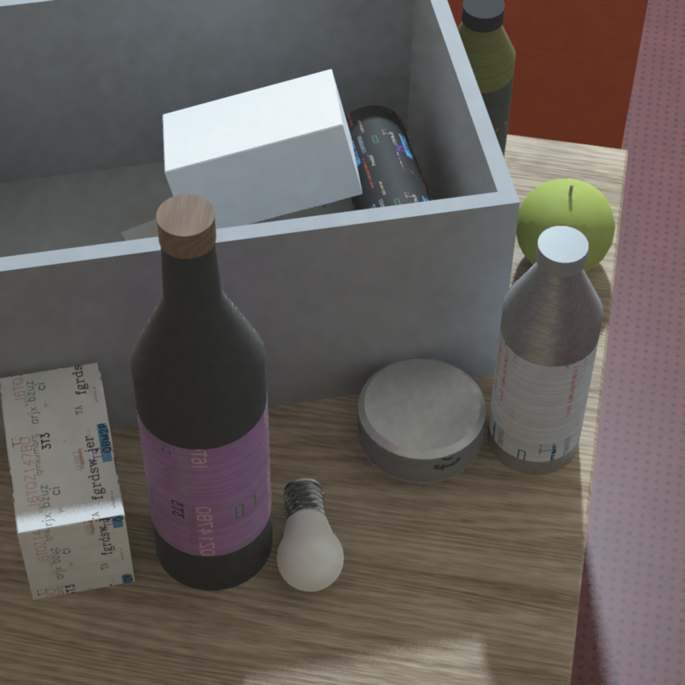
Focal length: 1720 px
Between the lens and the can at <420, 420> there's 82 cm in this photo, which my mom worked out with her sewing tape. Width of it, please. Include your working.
Distance from the camera = 82.0 cm (as stated)
Edges: (357, 420), (484, 420)
Size in pixels = 484 - 357 = 127 px
True size = distance from the camera · size in pixels / focal length = 82.0 · 127 / 1720 = 6.1 cm
